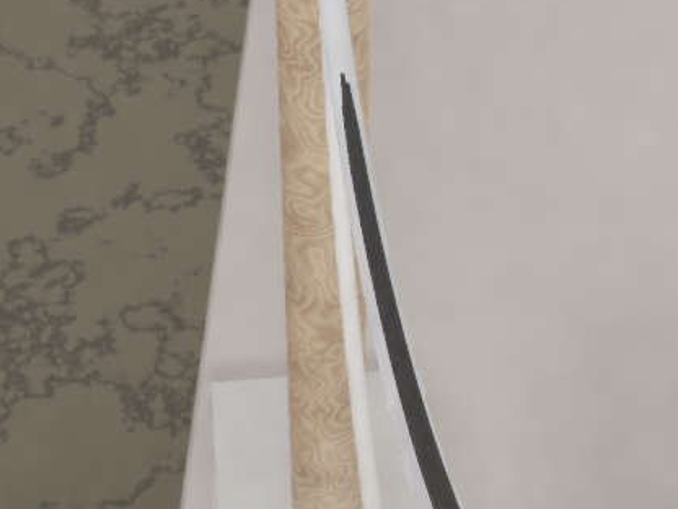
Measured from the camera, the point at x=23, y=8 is 212.5 centimeters away.
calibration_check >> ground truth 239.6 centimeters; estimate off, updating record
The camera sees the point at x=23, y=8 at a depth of 239.6 centimeters.
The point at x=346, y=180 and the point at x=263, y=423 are 32.7 centimeters apart.
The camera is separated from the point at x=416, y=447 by 35 centimeters.
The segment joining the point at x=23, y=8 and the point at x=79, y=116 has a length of 23.7 centimeters.
